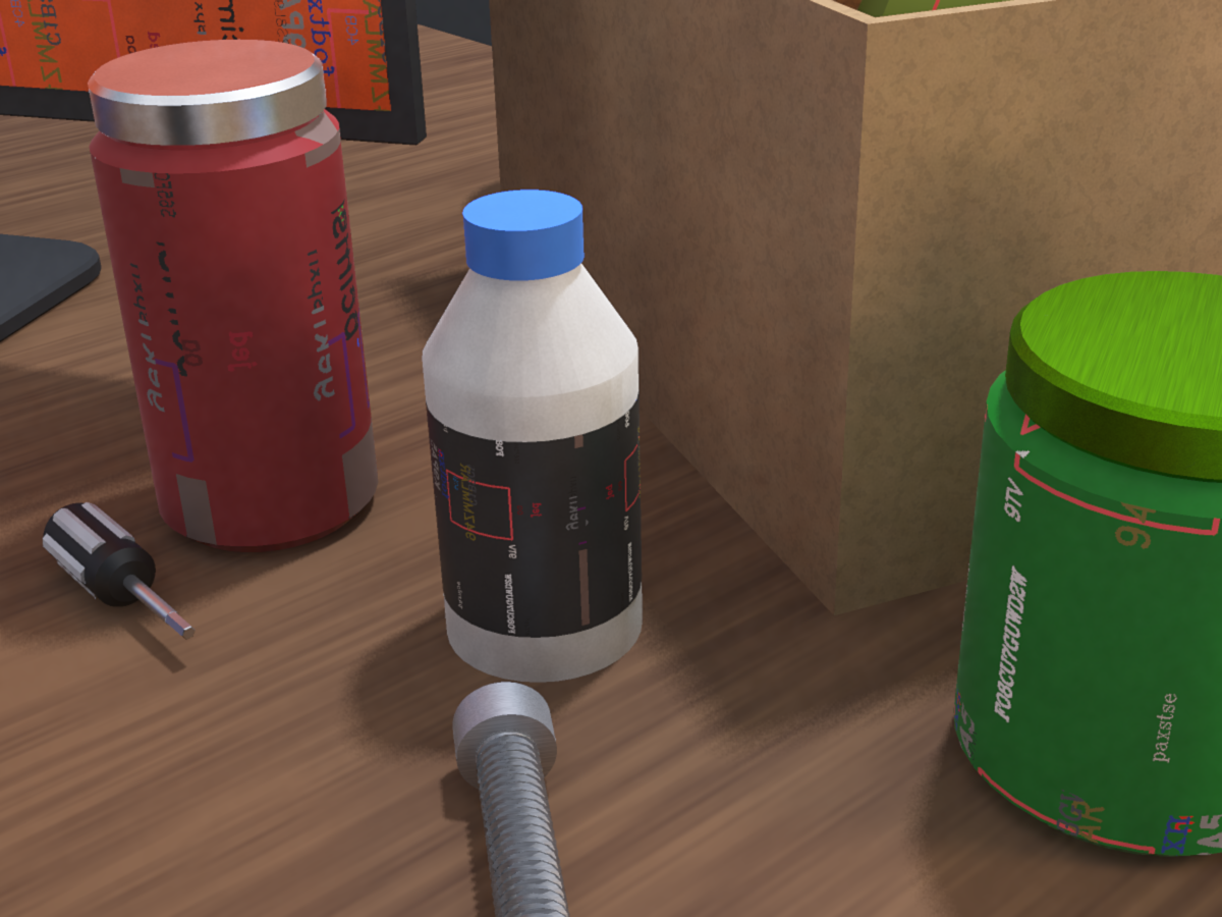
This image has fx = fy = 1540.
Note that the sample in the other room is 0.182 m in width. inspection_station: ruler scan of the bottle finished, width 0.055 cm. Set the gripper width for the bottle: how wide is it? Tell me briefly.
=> Roughly 0.055 m. The 0.055 cm figure must have the wrong number or unit.
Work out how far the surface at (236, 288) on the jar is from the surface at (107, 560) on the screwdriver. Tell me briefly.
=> It comes to 0.089 m.
